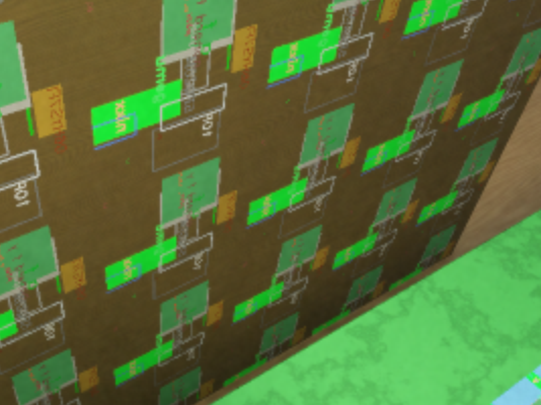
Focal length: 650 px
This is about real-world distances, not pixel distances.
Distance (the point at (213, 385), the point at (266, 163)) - 574mm
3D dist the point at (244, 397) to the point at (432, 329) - 194mm
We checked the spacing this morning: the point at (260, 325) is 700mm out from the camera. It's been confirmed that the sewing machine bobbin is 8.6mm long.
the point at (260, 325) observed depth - 700mm
